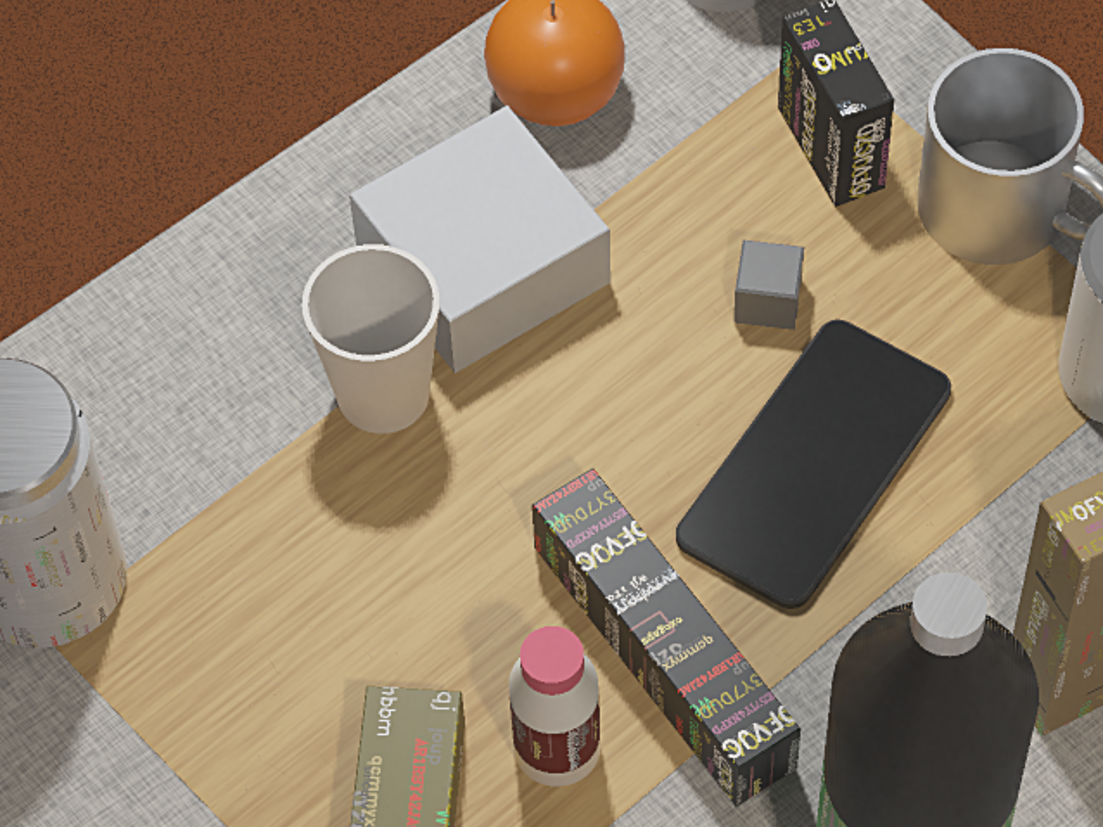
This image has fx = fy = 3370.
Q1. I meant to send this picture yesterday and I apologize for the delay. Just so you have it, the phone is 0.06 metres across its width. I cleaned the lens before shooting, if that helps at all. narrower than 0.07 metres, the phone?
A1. yes

